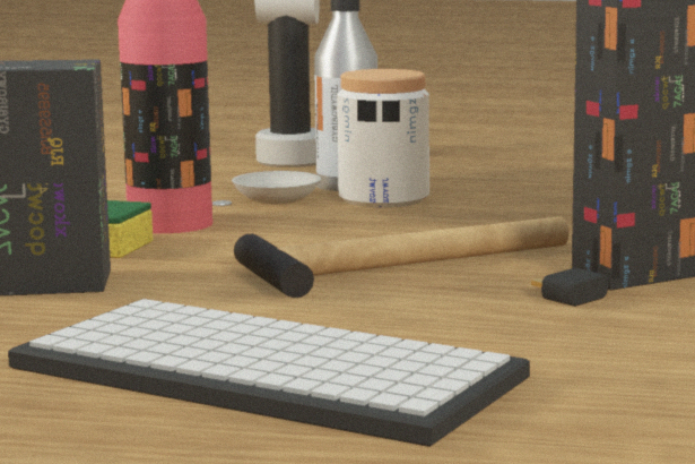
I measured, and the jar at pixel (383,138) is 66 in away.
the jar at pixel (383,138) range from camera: 66 in
